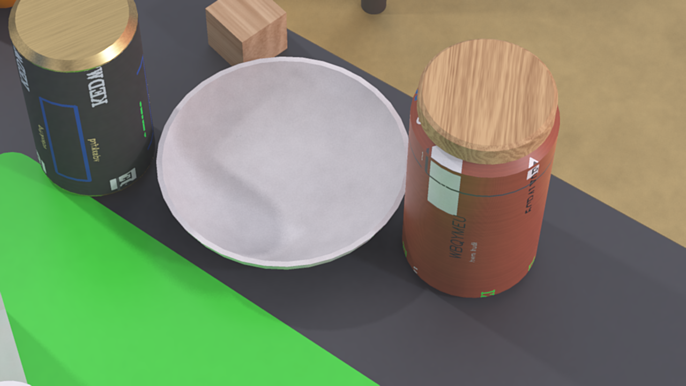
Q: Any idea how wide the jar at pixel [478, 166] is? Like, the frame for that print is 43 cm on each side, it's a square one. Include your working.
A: Distance: about 90.6 cm
Edge pixels: (407, 155), (549, 181)
Size in pixels = sqrt((549 - 407)^2 + (181 - 155)^2) = 144 px
Focal length: about 1810 px
Actual size = distance * size in pixels / focal length = 90.6 * 144 / 1810 = 7.2 cm
